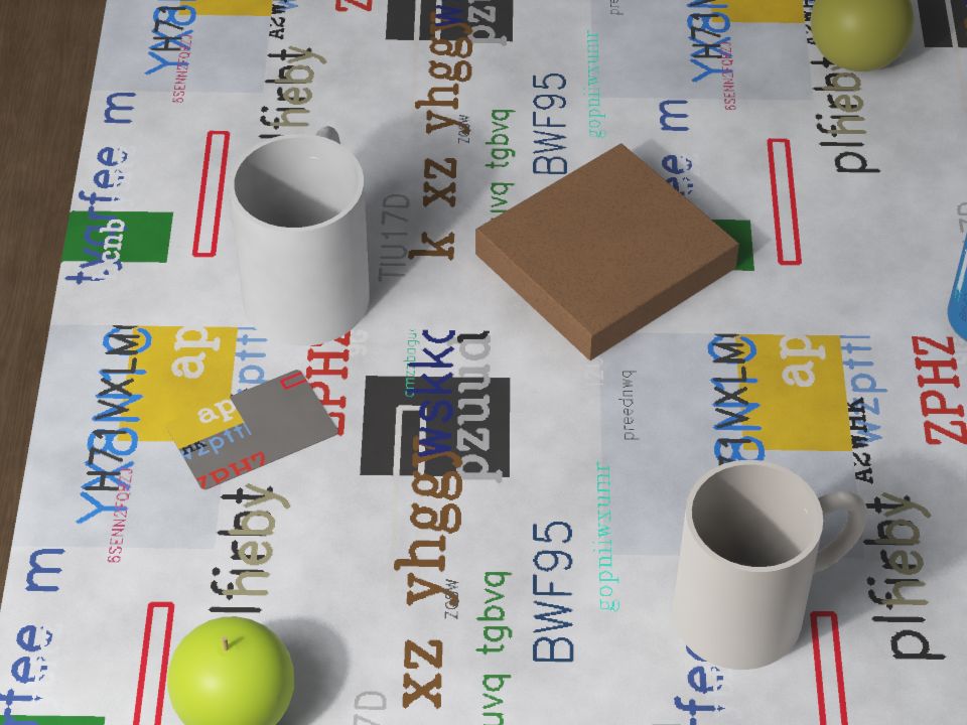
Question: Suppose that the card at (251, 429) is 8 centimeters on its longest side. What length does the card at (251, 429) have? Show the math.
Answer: Actual size = 8.0 cm (as stated)
No estimate is needed, so the answer is 8.0 cm.
